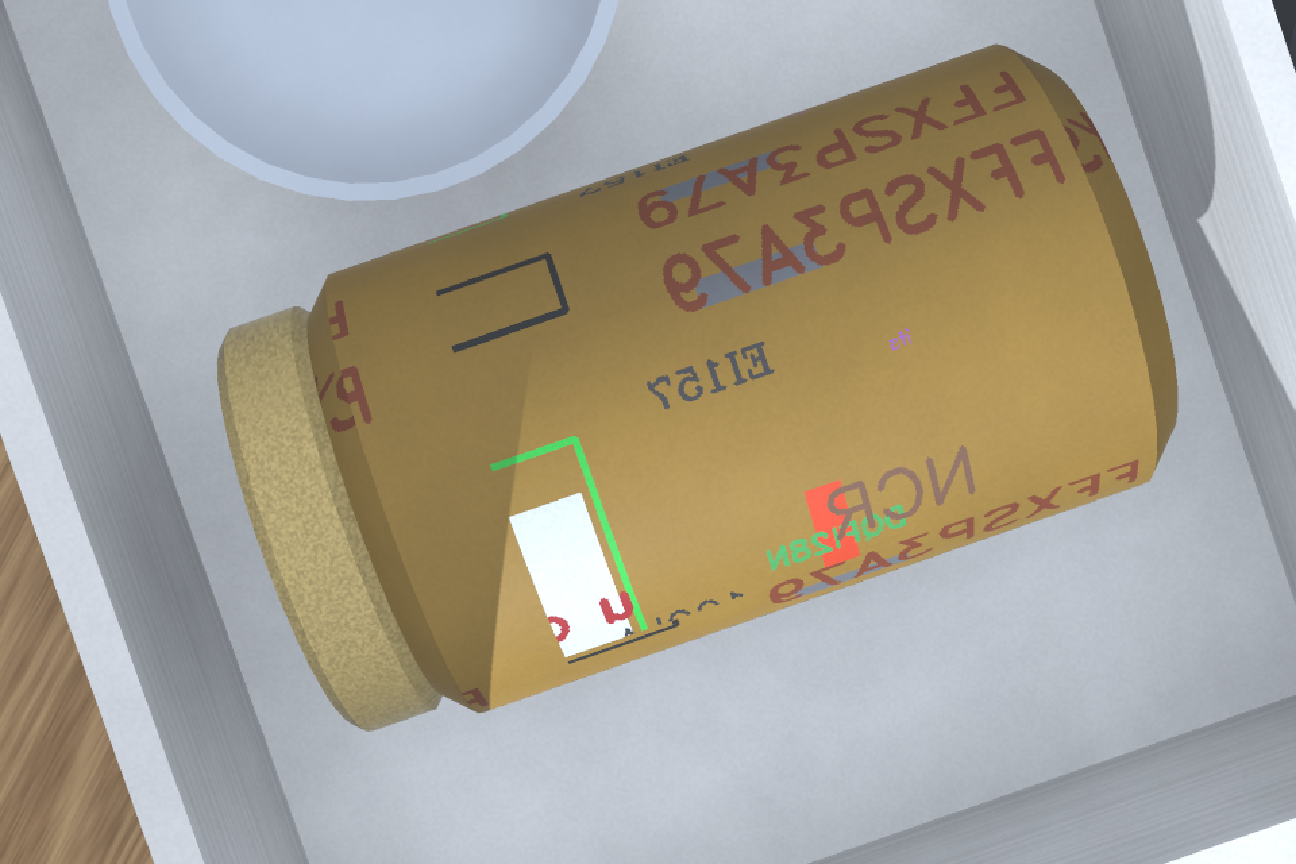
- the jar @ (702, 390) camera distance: 33.1 cm.
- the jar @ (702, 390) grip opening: 7.3 cm.
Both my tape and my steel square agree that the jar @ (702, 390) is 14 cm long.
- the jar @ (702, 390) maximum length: 14 cm.
